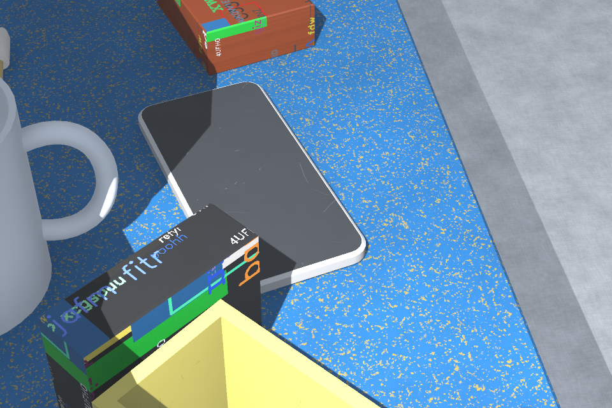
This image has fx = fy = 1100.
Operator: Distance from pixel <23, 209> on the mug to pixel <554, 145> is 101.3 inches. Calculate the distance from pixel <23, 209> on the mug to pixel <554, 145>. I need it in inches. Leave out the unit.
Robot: 101.3
